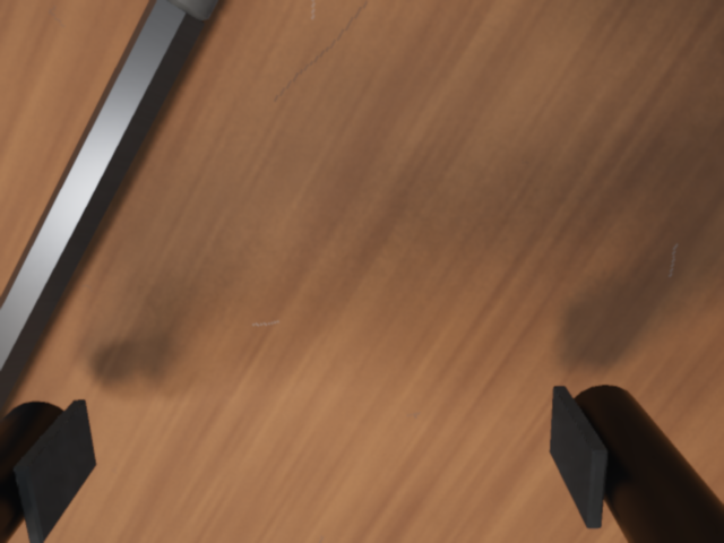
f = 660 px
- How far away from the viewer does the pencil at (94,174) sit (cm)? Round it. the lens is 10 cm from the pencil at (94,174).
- The camera is 10 cm from the pencil at (94,174).
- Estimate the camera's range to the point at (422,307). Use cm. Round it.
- 11 cm from the camera.
